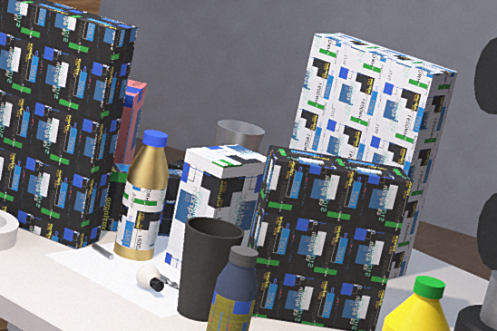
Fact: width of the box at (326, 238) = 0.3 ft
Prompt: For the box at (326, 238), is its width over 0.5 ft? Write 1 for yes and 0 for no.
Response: 0

